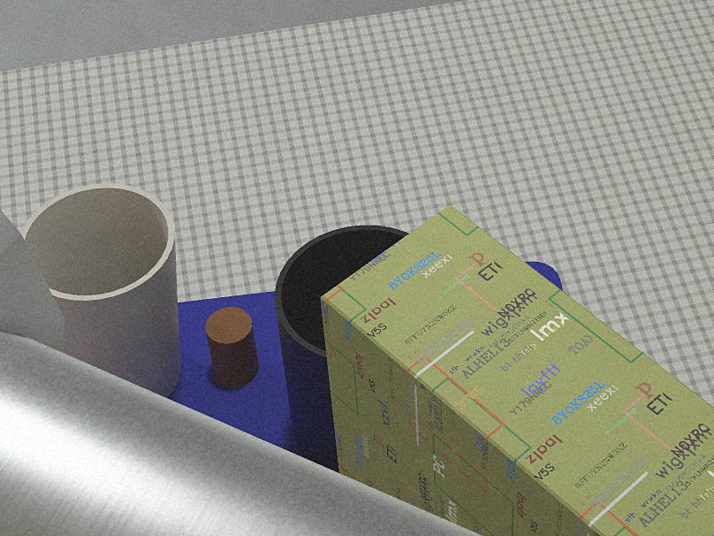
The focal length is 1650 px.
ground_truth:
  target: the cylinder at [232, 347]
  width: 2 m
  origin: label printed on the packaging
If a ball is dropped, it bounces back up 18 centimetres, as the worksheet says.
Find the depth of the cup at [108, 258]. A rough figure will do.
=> The camera is 85 centimetres from the cup at [108, 258].
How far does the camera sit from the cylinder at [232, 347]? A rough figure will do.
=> The cylinder at [232, 347] sits about 85 centimetres away.
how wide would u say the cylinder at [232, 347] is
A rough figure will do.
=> It looks closer to 2 centimetres, so I'd double-check that 2 m.
